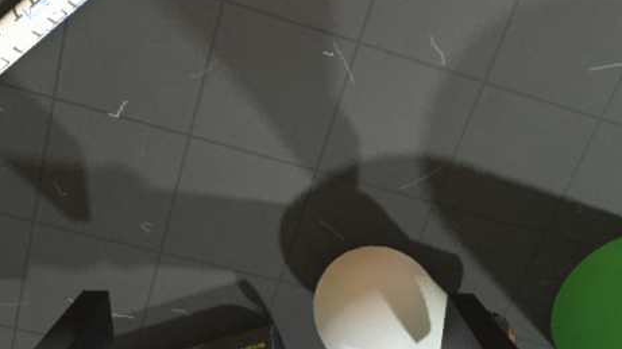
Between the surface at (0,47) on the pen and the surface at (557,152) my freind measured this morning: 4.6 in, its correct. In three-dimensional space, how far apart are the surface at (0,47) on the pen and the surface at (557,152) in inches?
4.6 in
